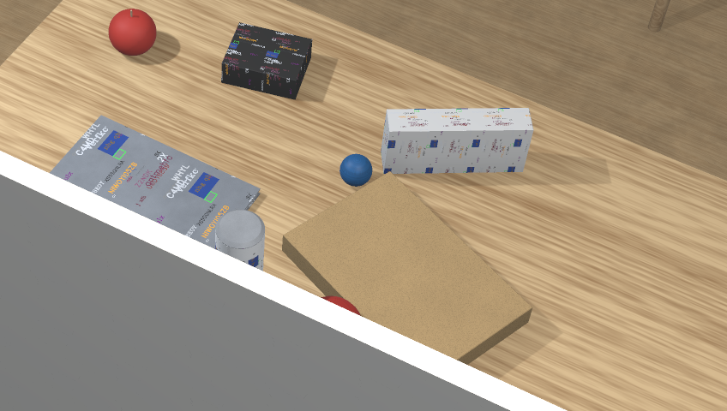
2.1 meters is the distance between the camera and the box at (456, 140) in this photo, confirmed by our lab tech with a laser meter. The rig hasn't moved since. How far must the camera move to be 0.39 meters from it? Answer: That would be 1.71 meters.
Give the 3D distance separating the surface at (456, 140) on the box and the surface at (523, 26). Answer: 1.68 meters
